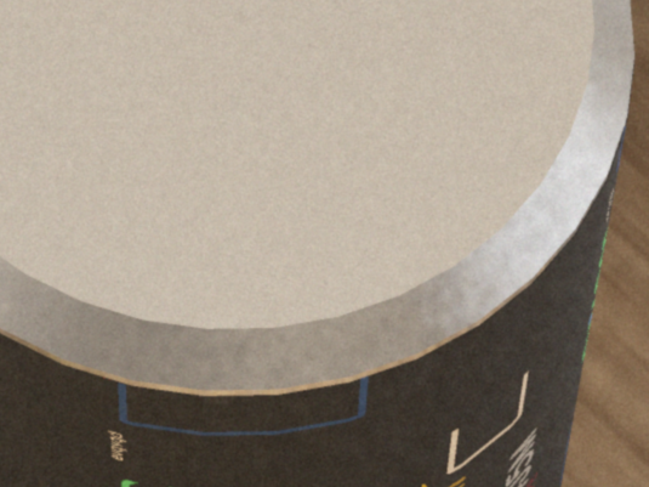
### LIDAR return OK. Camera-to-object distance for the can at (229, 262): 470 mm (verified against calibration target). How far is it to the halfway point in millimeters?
235 mm

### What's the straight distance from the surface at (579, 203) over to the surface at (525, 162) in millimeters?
8 mm

